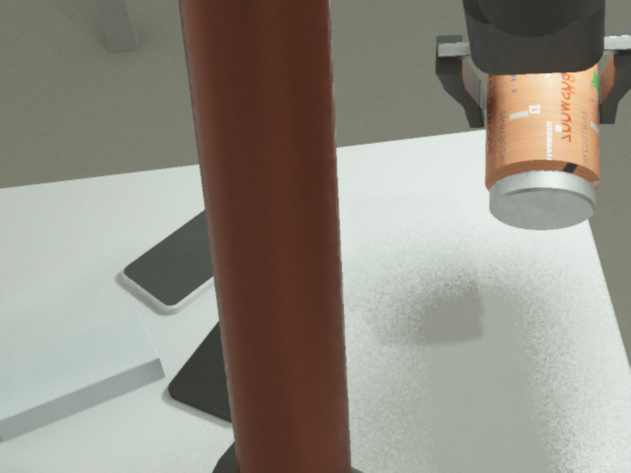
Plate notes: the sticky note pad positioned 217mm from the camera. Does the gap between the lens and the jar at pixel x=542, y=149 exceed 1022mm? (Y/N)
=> N
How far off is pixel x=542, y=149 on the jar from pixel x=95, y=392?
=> approx. 392mm
